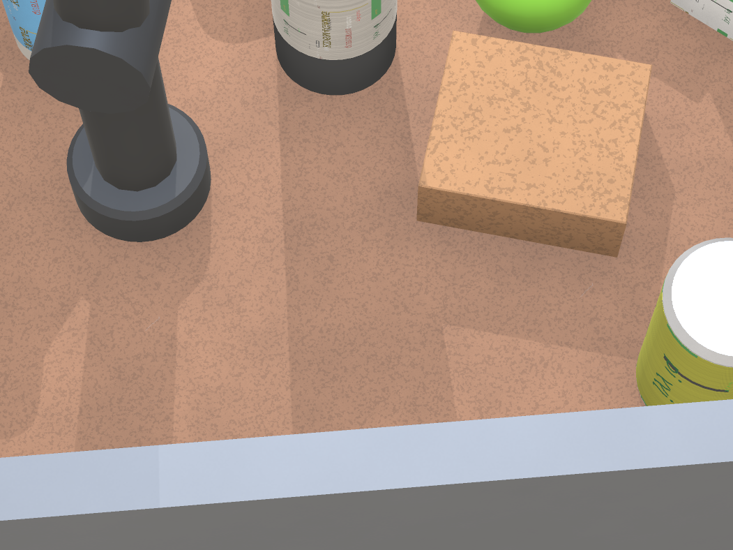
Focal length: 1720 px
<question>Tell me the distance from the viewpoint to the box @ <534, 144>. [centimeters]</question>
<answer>100.3</answer>
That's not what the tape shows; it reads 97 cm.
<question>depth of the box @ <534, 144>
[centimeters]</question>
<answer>97</answer>
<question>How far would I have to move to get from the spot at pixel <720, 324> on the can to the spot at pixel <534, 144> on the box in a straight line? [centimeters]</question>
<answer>17.4</answer>
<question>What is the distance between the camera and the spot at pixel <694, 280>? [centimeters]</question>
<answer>86.1</answer>
